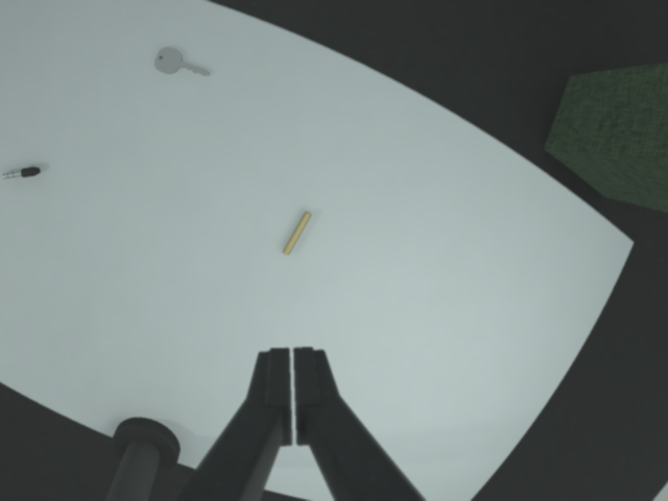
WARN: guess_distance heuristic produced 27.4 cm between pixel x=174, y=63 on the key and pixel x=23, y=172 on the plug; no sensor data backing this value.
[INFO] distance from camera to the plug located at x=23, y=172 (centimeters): 33
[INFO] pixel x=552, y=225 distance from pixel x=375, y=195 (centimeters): 23.1
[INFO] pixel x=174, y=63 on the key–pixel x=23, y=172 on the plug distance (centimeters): 19.9
